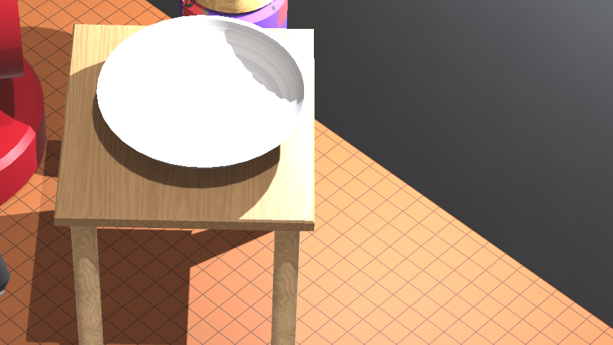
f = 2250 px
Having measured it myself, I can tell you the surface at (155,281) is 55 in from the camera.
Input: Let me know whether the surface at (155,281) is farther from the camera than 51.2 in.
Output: Yes.
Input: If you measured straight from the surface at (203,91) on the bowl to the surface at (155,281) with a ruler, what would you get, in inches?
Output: 6.3
